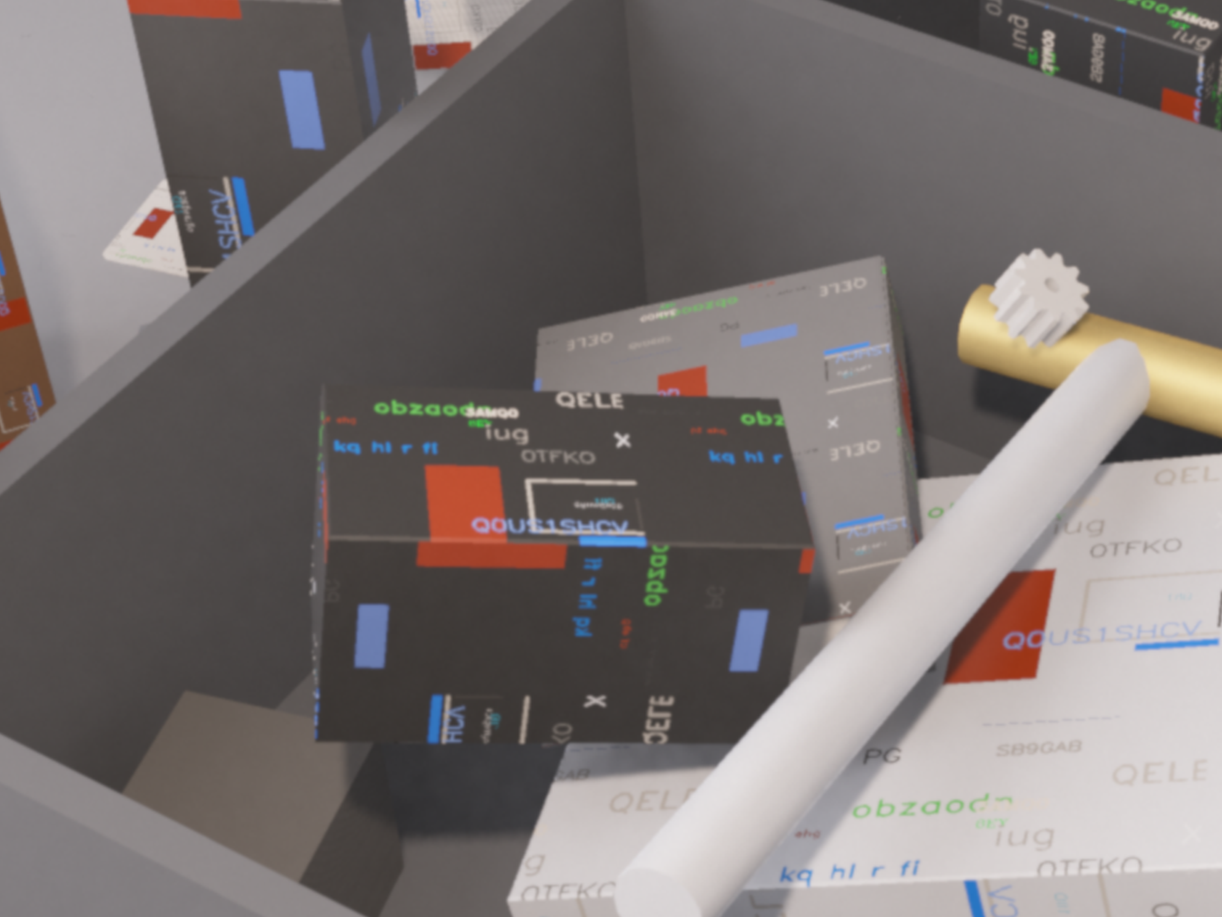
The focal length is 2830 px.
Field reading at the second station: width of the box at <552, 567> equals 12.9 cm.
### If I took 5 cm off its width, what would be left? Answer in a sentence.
It works out to 7.9 cm.

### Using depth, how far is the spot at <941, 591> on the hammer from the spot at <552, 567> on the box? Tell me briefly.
Straight line: 11.6 cm.

